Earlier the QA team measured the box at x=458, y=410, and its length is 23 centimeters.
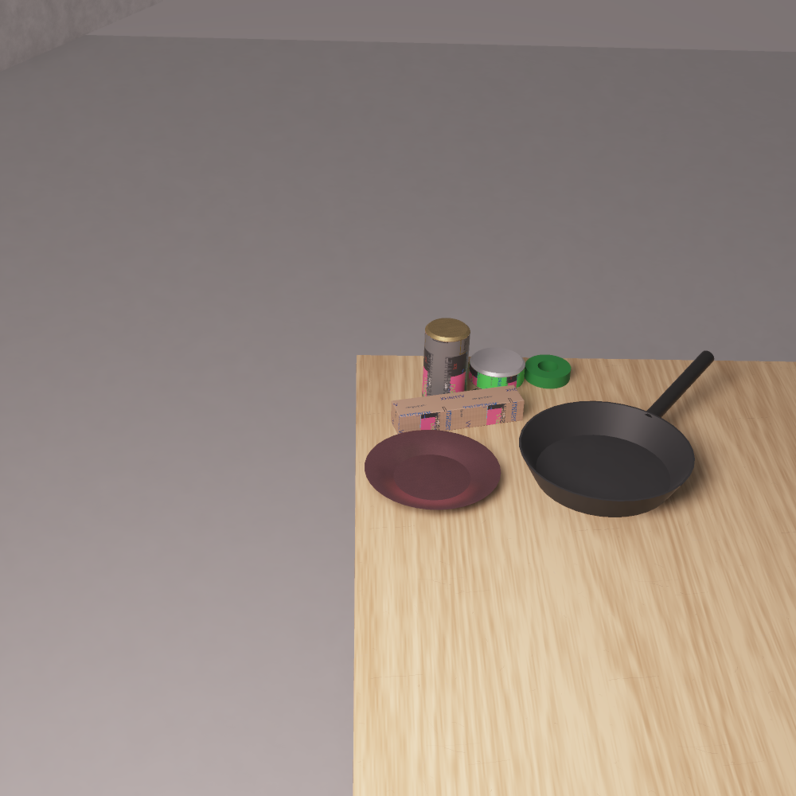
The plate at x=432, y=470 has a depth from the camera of 213 centimeters.
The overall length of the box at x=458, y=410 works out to 23 centimeters.
